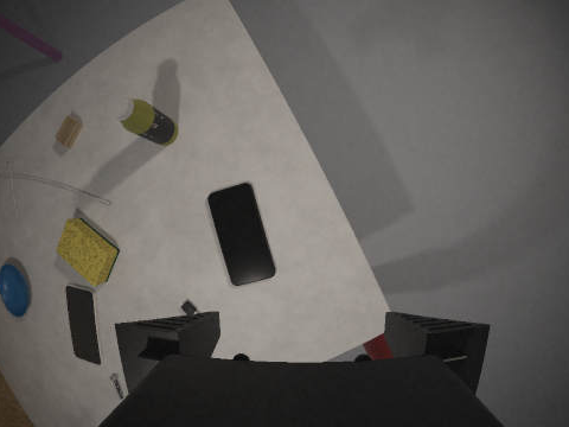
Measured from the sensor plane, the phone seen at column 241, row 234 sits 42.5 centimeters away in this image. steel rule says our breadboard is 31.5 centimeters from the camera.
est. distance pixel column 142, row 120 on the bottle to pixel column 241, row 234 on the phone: 20.6 centimeters
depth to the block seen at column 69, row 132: 42.3 centimeters
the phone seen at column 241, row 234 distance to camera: 42.5 centimeters
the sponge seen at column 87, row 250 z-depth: 40.6 centimeters
